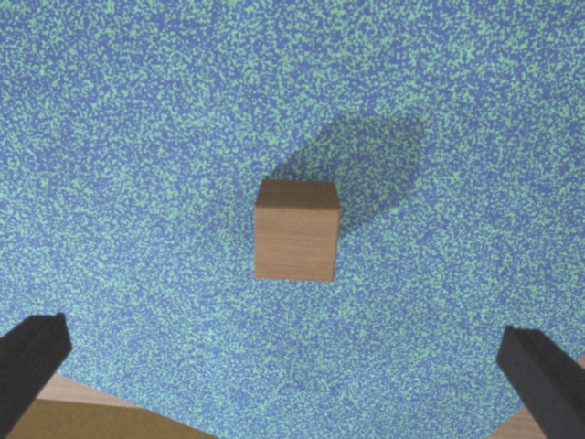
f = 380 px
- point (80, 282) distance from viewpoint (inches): 9
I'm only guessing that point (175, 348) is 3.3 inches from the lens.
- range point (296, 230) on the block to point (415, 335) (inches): 4.8
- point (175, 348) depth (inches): 9.7
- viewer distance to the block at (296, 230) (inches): 6.7
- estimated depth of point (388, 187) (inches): 7.8
